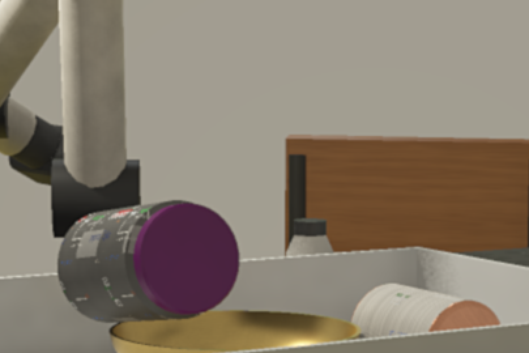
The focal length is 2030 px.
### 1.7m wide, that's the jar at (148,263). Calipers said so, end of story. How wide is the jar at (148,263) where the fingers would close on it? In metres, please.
I think there's been a mix-up: it looks like 0.08m, not 1.7m.

